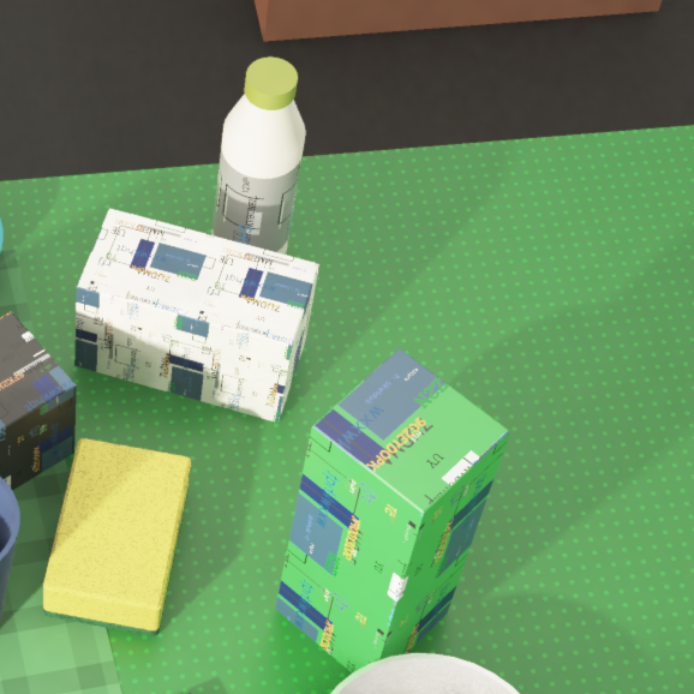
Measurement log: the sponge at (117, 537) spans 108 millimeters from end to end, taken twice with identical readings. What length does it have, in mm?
108
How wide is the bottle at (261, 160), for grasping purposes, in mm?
48
